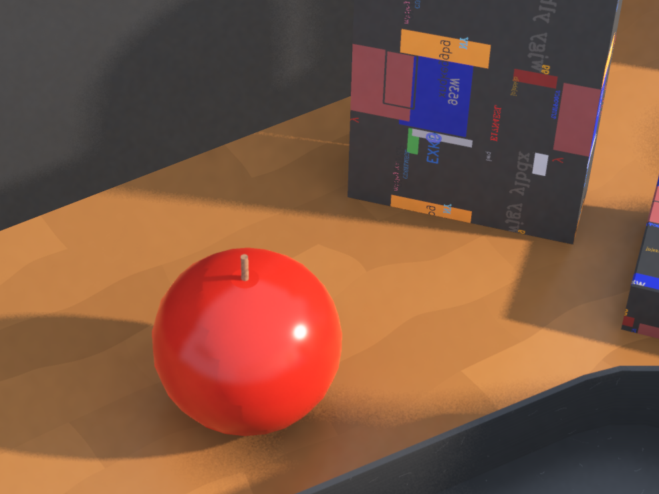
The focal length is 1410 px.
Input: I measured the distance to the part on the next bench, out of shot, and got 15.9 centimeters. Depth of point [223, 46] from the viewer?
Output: around 82.4 centimeters
